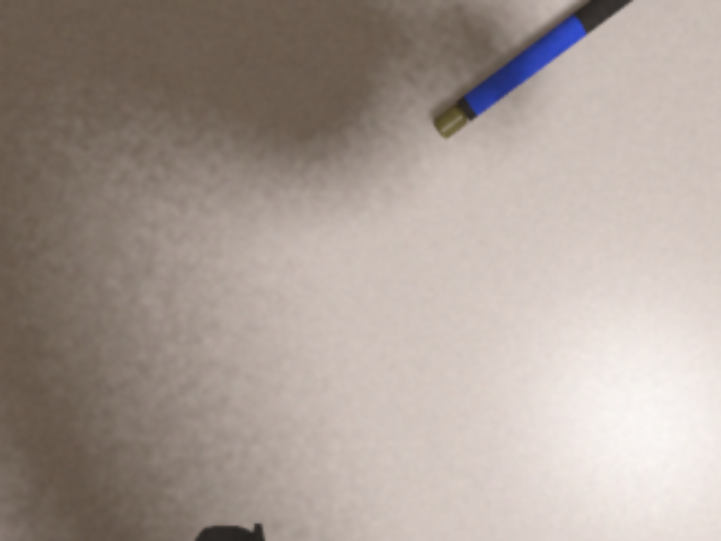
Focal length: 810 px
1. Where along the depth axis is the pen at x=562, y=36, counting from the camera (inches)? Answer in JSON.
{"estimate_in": 8.9}
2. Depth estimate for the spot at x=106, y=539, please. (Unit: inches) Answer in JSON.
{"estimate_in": 11.1}
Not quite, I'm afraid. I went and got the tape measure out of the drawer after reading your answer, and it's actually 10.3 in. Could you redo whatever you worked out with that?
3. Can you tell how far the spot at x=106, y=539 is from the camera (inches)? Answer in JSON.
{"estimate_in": 10.3}
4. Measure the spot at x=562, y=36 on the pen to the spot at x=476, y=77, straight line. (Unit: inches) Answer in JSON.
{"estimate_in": 1}
